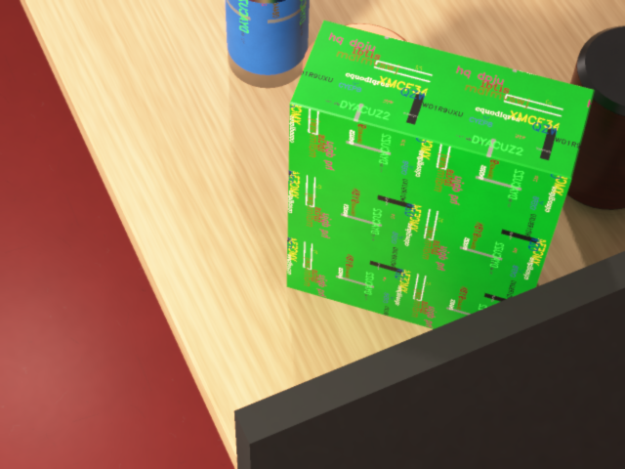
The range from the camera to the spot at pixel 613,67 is 33.2 inches.
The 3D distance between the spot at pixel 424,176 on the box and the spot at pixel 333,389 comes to 4.9 inches.
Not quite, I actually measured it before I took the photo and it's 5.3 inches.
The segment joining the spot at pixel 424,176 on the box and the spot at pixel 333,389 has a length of 5.3 inches.
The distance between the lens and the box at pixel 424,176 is 31 inches.
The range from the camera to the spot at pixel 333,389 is 29.7 inches.
